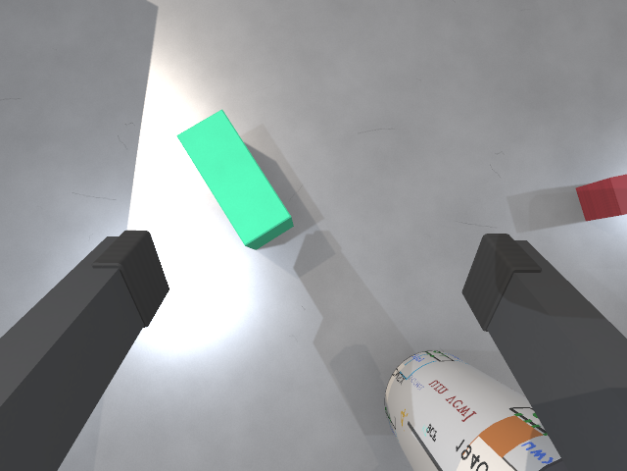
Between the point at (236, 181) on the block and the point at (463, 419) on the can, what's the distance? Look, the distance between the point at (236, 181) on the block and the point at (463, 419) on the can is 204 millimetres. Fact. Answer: 204 millimetres
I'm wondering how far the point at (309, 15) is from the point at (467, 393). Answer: 345 millimetres
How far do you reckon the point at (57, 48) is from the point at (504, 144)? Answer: 434 millimetres
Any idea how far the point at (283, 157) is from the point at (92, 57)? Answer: 205 millimetres
